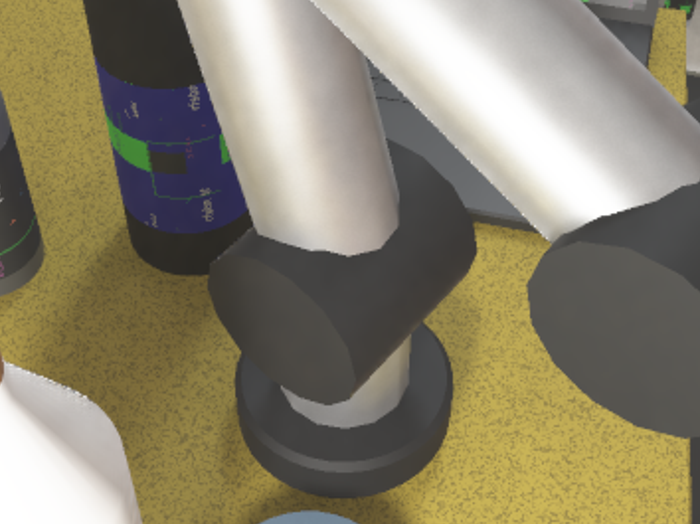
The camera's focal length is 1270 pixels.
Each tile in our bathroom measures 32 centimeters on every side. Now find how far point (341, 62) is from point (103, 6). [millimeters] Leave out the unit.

172

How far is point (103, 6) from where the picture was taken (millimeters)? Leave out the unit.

653

